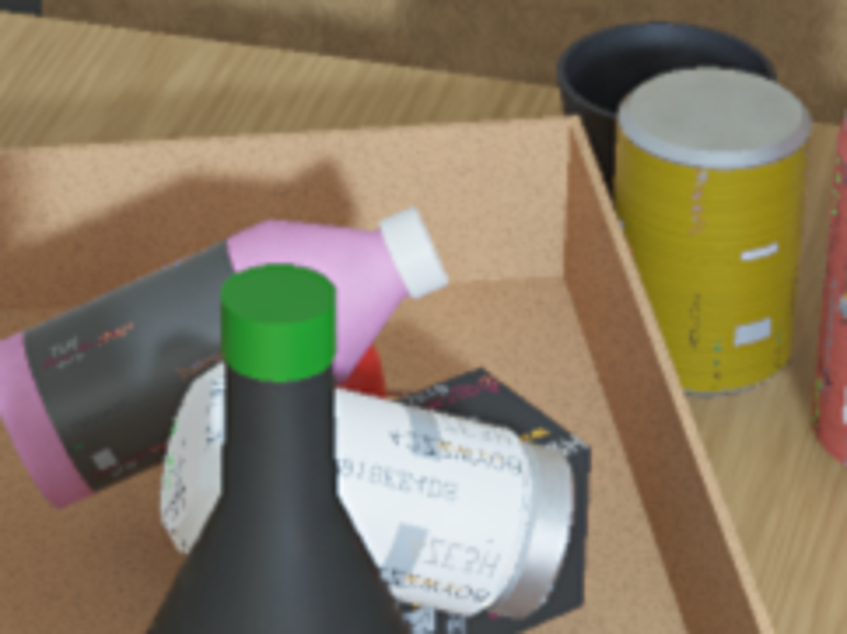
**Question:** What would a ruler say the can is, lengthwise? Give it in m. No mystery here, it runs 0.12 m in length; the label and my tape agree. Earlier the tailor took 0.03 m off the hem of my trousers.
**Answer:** 0.12 m

